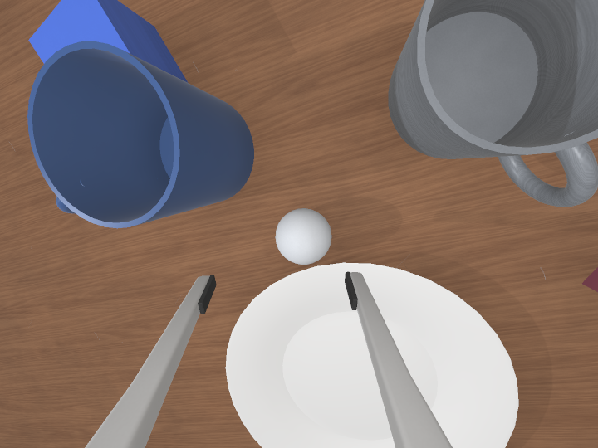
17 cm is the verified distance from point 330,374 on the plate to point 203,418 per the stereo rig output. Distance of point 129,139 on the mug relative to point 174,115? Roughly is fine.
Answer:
10 cm
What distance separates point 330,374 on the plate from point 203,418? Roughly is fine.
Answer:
17 cm
